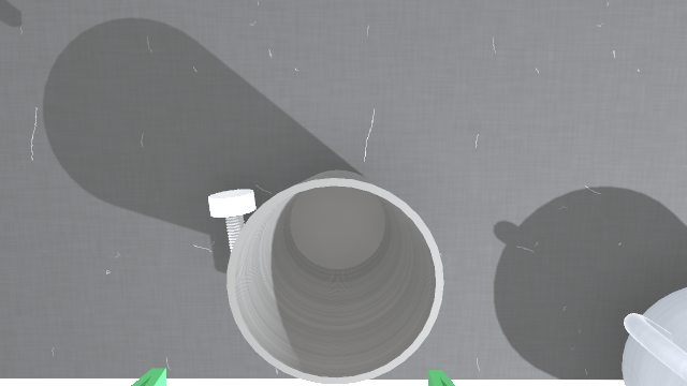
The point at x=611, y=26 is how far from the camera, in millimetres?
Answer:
302
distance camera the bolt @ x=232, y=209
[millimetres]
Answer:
297
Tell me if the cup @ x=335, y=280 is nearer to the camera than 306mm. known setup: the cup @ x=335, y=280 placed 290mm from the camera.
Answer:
Yes
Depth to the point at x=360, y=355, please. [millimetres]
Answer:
226
